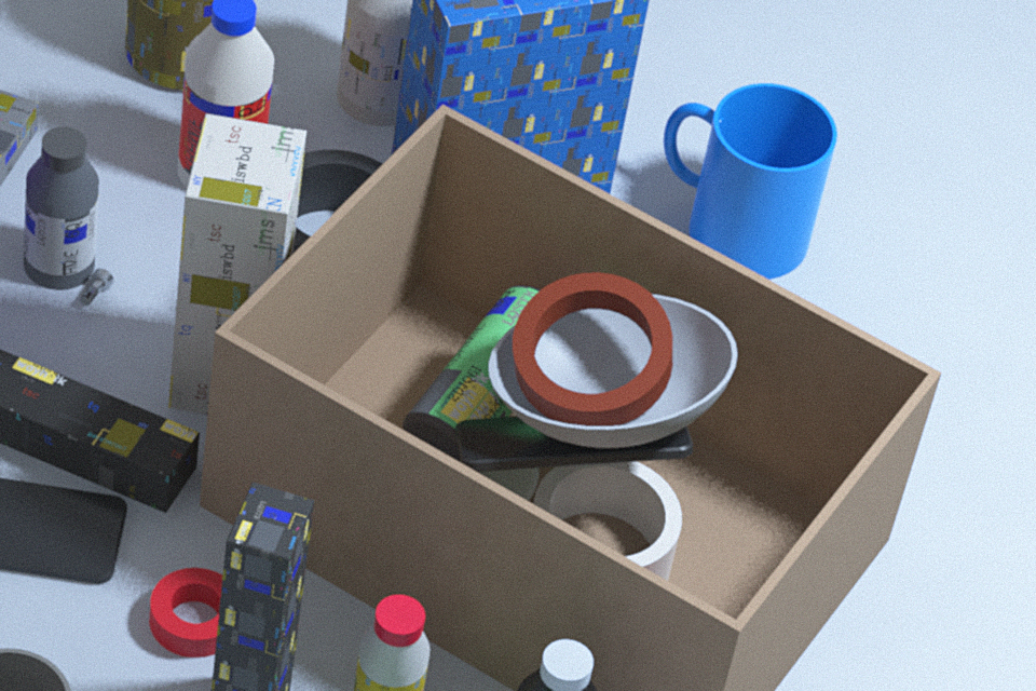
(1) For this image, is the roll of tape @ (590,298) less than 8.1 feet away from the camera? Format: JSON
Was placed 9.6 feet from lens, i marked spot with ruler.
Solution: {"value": false}
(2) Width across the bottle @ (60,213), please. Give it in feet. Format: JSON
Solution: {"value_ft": 0.2}
